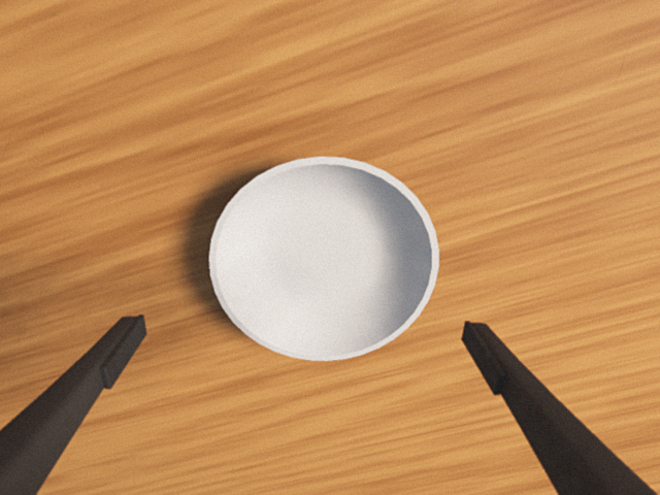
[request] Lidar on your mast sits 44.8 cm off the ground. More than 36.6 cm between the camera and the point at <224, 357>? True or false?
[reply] False
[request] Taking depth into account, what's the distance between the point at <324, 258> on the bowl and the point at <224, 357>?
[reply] 9.1 cm
